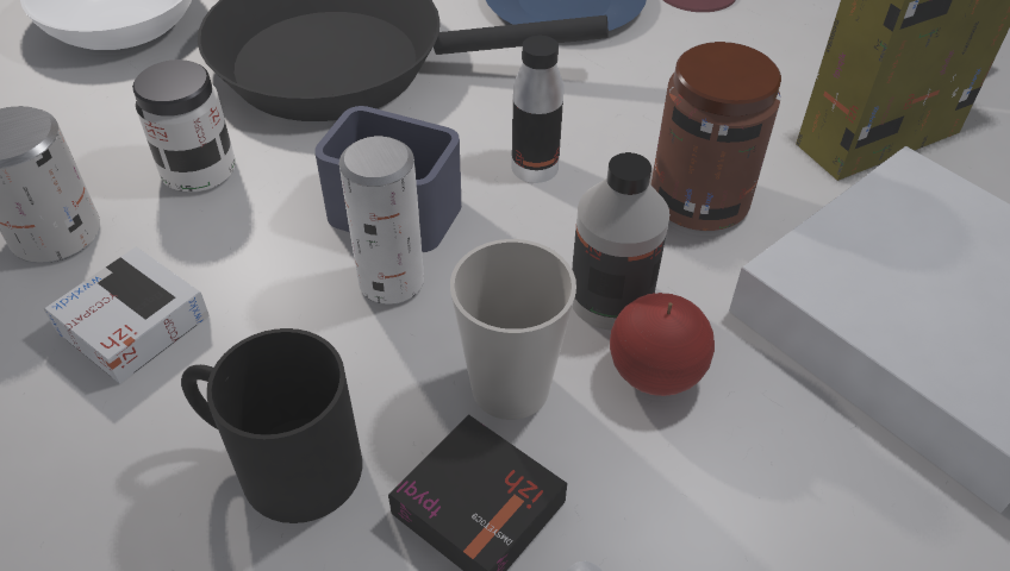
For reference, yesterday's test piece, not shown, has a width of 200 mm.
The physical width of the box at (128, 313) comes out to 88 mm.
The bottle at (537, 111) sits 773 mm from the camera.
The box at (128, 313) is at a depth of 687 mm.
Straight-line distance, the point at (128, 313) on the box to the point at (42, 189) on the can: 123 mm.
